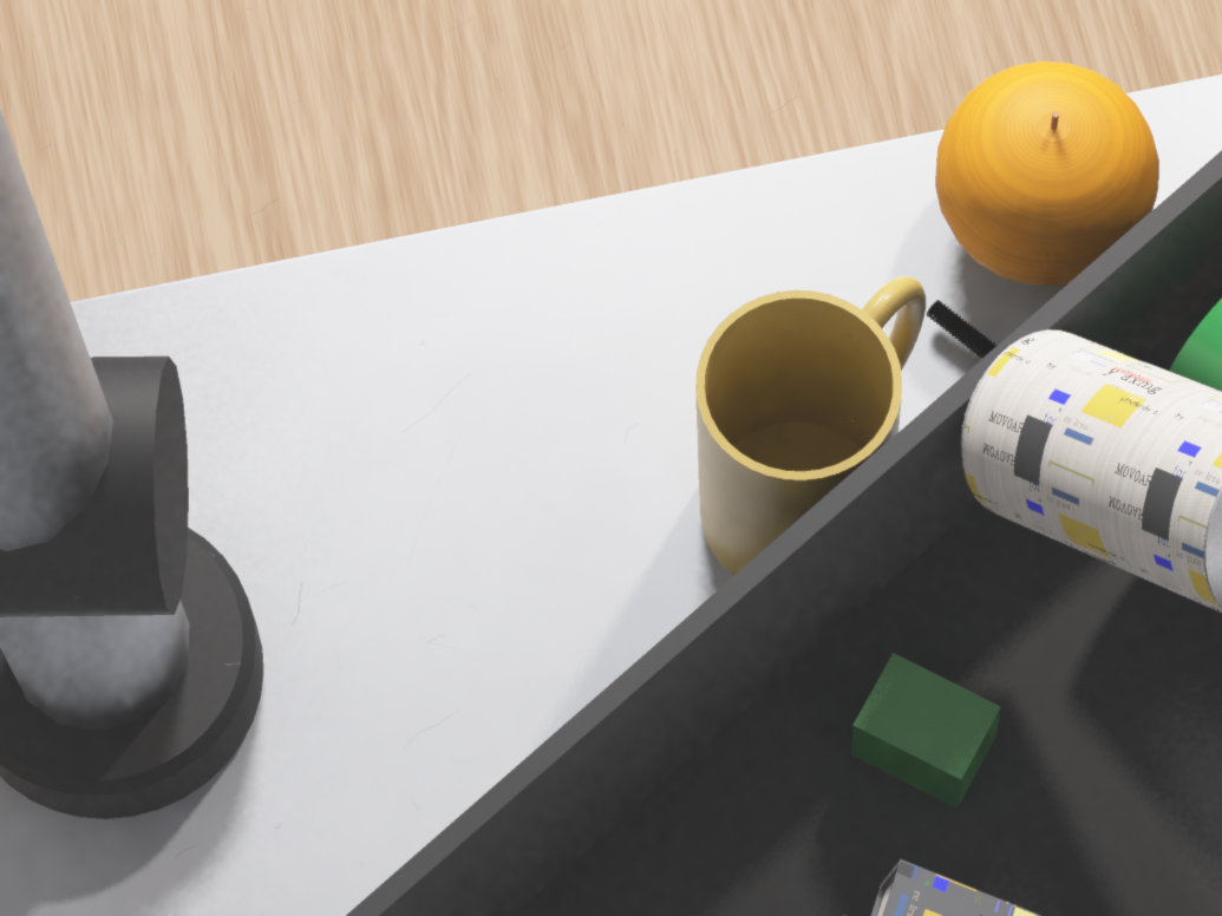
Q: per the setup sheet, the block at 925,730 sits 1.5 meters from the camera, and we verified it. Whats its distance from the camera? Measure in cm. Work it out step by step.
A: Depth = 150.0 cm (from the question)
Answer: 150.0 cm
